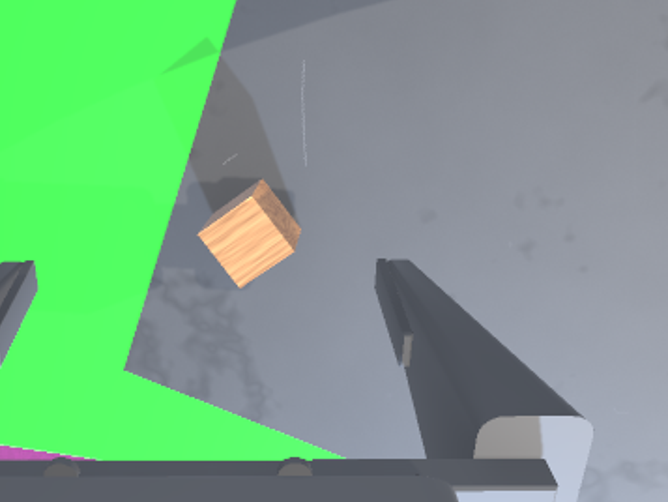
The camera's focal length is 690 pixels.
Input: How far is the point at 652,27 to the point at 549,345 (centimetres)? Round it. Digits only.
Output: 11
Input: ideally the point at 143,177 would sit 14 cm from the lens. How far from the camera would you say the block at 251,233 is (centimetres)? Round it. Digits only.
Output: 22
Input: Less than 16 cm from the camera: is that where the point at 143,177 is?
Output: no
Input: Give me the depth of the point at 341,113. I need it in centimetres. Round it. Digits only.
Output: 23
